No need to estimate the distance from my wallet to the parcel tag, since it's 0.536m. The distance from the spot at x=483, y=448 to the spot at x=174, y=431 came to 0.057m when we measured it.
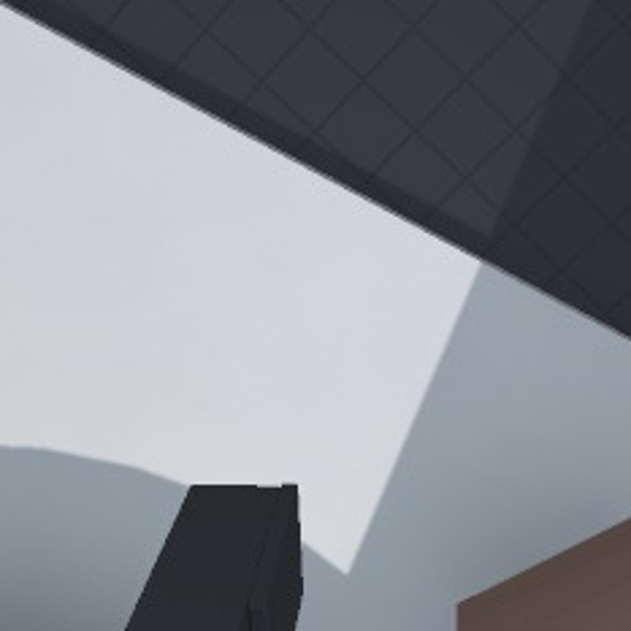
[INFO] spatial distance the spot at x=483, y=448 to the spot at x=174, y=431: 0.057m
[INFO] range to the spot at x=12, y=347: 0.164m
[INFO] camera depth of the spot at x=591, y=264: 0.145m
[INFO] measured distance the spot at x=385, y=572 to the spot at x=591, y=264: 0.073m
